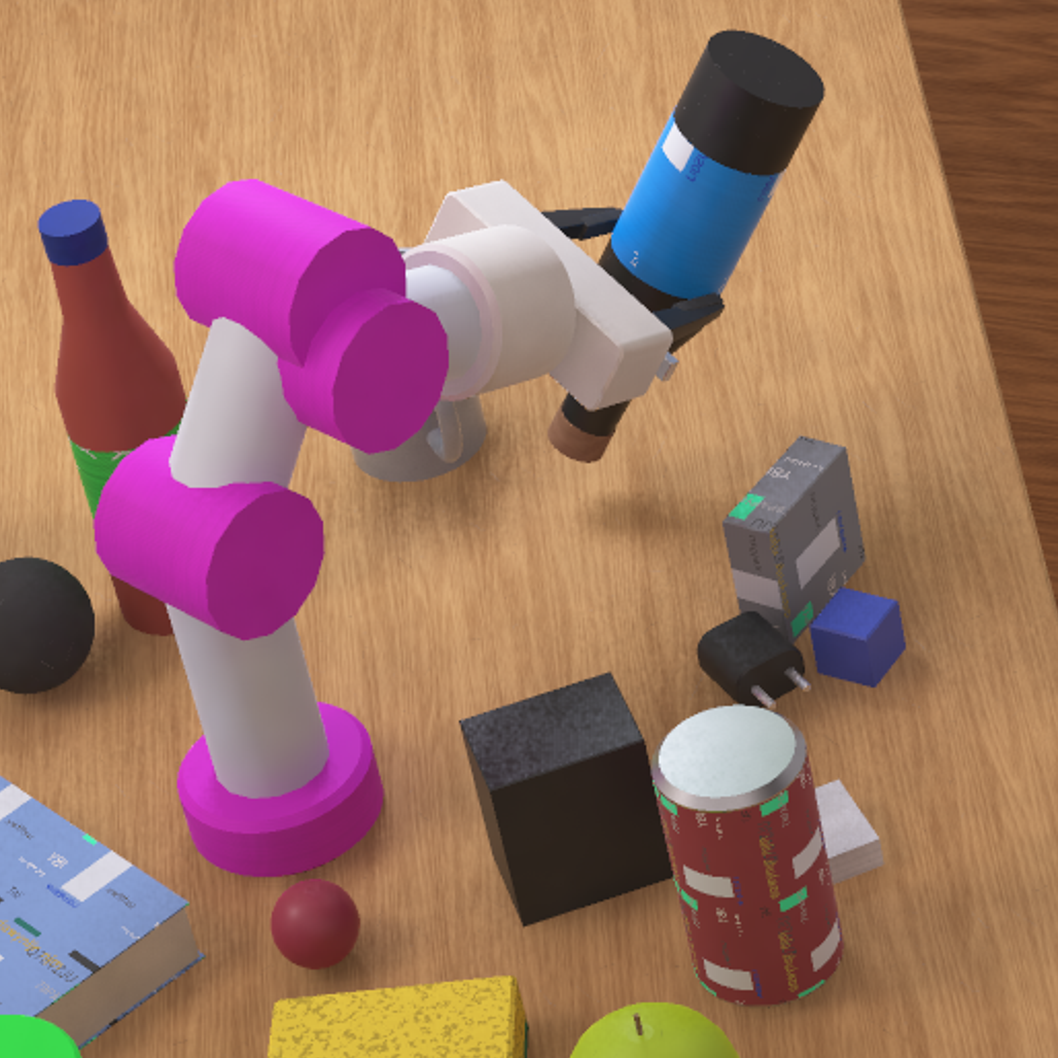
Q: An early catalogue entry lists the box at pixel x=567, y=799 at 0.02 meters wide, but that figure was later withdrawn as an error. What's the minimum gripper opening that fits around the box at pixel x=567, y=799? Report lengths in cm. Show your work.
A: Depth ≈ 196.3 cm
Edges: (487, 825), (649, 772)
Apparent span = √((649 - 487)² + (825 - 772)²) = 170 px
Focal length ≈ 4480 px
Physical span = depth · apparent span / focal length = 196.3 · 170 / 4480 = 7.4 cm
